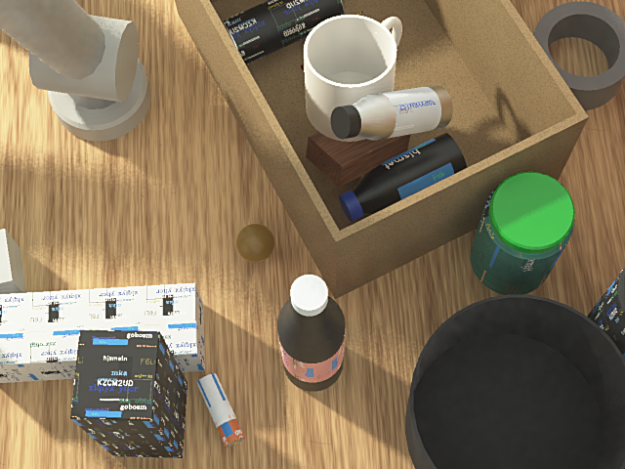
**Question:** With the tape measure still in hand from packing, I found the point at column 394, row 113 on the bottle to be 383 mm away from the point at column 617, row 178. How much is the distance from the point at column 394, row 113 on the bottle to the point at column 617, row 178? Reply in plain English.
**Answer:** From what you told me, 383 mm.

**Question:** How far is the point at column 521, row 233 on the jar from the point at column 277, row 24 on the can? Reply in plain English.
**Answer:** I get 481 mm.

